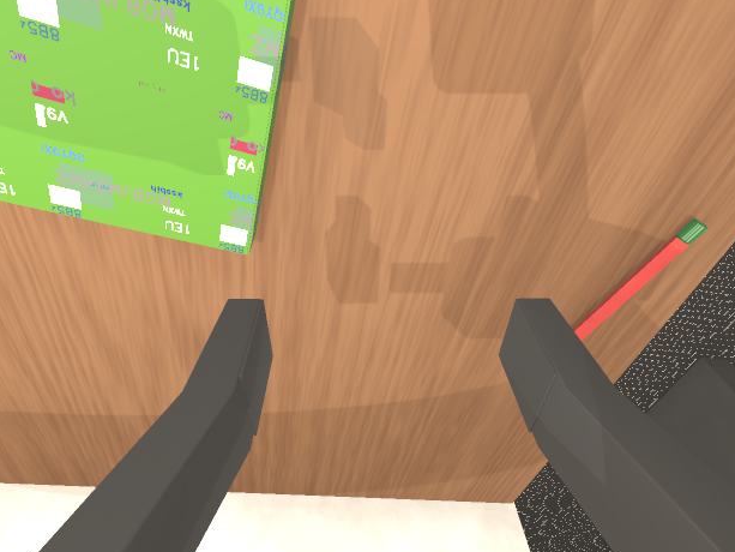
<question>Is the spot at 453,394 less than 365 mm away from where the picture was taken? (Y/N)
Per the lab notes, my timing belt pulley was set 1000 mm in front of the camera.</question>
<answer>Y</answer>
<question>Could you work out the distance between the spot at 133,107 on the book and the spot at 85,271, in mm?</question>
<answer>117 mm</answer>
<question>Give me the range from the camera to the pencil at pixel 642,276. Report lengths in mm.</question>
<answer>242 mm</answer>
